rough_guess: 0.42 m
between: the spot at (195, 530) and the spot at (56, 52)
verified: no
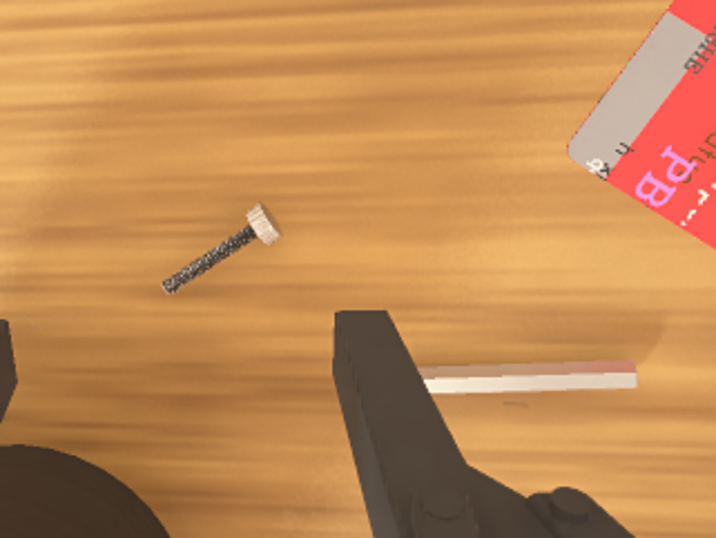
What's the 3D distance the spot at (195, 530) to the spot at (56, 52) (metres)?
0.129 m
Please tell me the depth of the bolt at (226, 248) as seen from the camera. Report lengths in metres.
0.177 m
